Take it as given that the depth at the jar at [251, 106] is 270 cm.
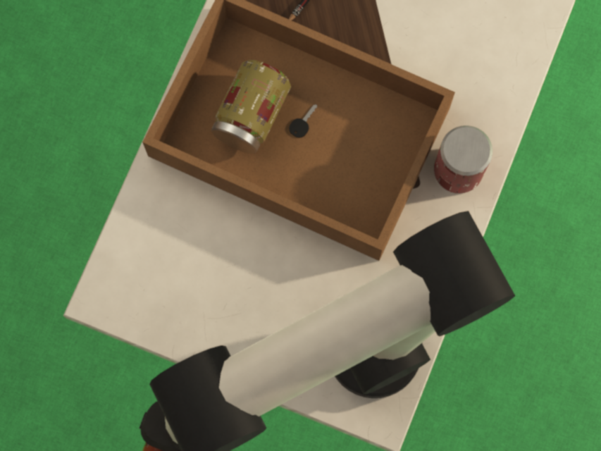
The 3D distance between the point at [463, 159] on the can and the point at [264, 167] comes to 41 cm.
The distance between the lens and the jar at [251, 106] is 270 cm.
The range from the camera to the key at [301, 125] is 280 cm.
